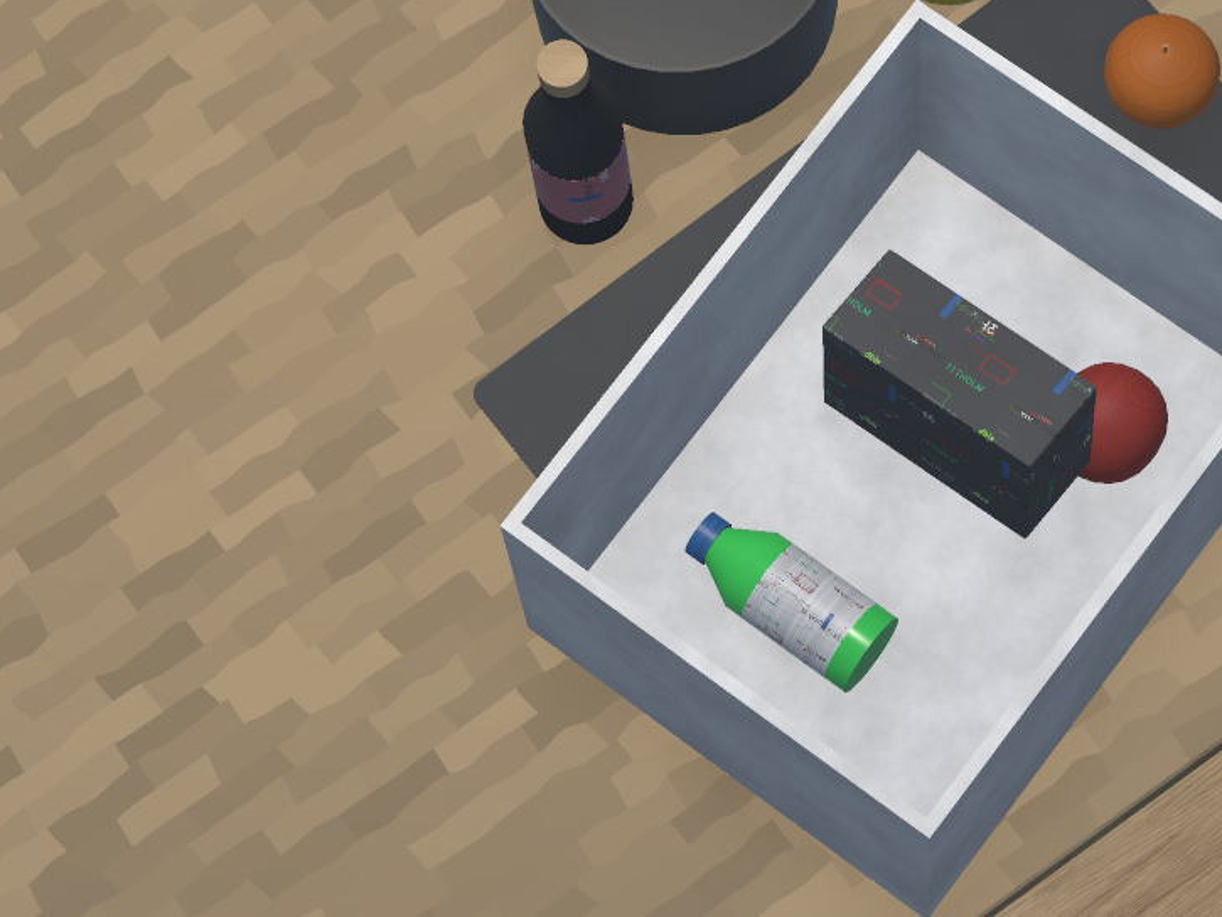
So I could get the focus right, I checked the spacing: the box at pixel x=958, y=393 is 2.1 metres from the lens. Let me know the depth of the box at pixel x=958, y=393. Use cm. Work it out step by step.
Depth ~ 210.0 cm (given)
Answer: 210.0 cm
